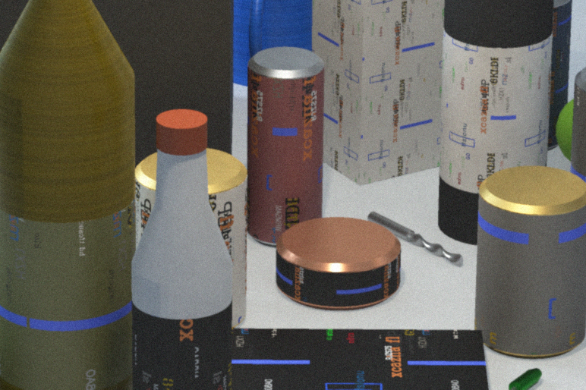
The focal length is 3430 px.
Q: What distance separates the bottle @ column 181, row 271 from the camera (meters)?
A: 2.02 m
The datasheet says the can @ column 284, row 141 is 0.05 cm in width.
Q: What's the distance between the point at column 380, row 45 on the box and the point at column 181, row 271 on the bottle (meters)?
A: 0.49 m
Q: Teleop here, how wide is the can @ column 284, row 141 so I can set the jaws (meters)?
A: 0.05 cm can't be right. It looks like about 0.05 m.
